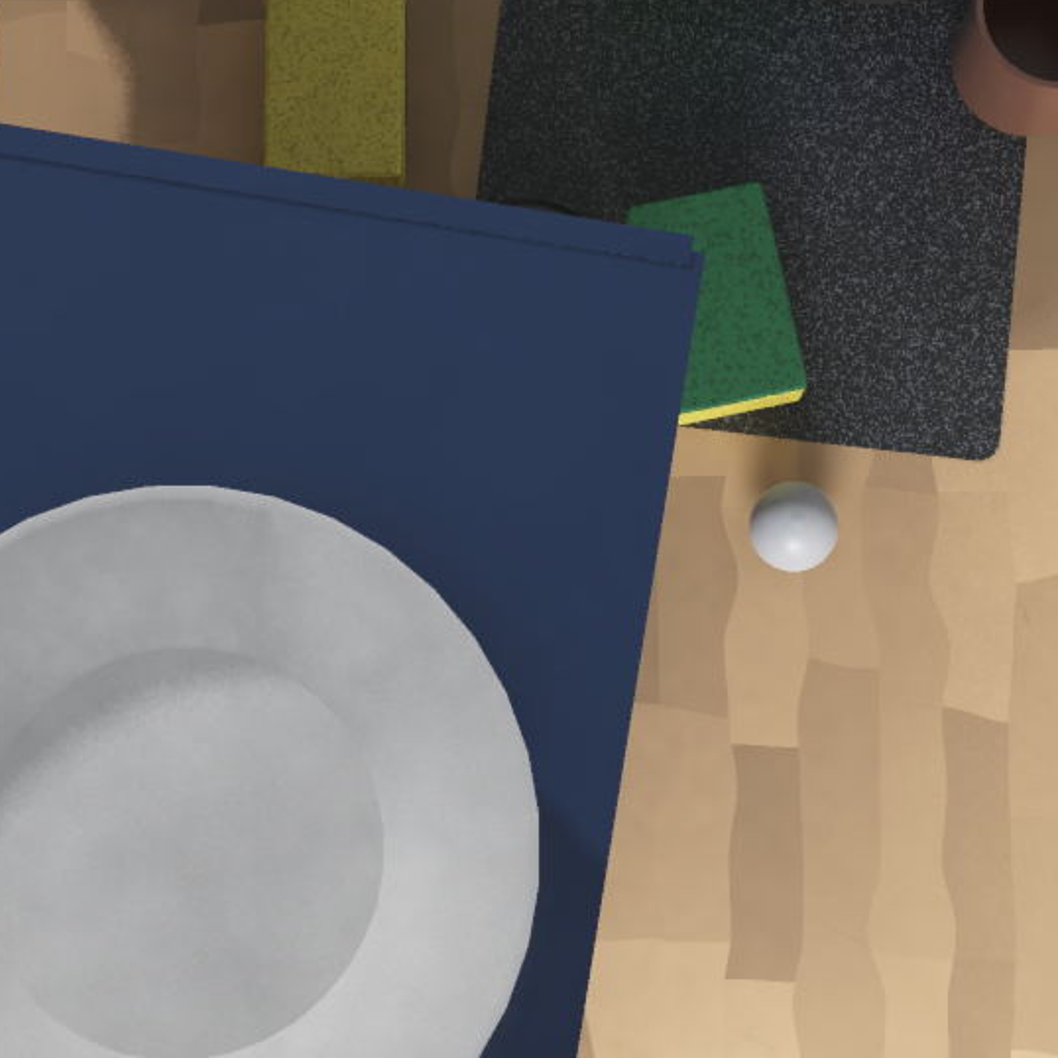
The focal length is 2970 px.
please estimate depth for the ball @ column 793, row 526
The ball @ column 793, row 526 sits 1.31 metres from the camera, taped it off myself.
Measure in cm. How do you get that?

Distance = 131.0 cm (given)
There's nothing to calculate: the depth is 131.0 cm.
